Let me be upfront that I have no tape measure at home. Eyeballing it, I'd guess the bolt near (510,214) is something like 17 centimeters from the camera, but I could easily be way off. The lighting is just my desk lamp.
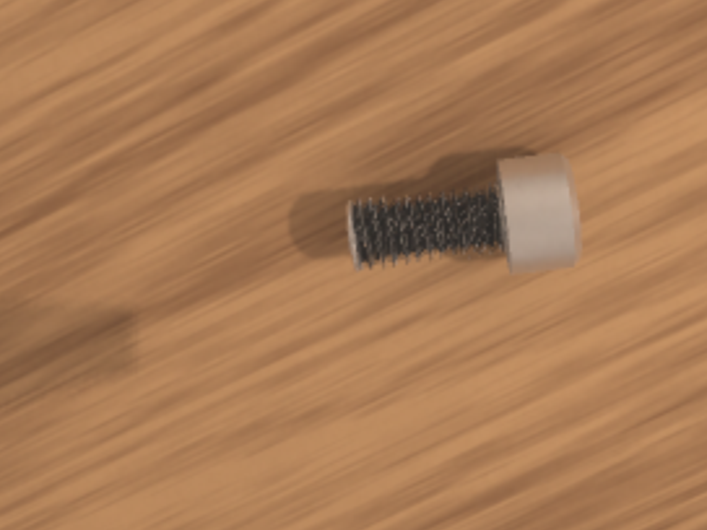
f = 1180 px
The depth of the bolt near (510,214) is 18 centimeters.
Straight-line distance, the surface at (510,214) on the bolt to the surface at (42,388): 8.9 centimeters.
